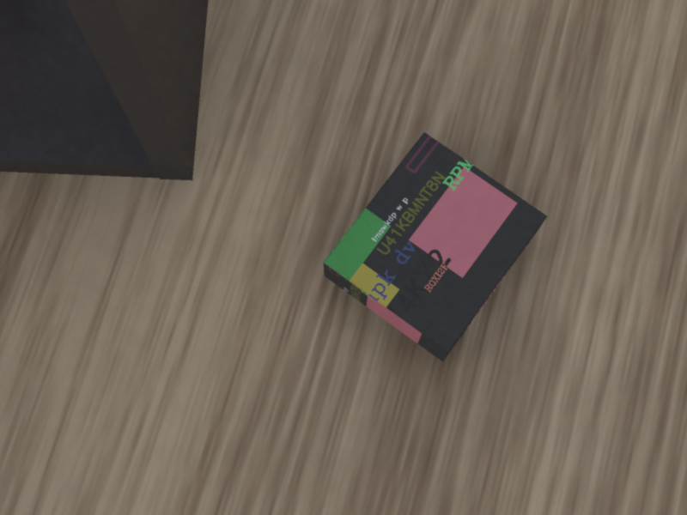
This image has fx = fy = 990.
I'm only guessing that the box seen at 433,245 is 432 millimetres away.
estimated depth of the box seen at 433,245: 461 millimetres
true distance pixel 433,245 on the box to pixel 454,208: 21 millimetres
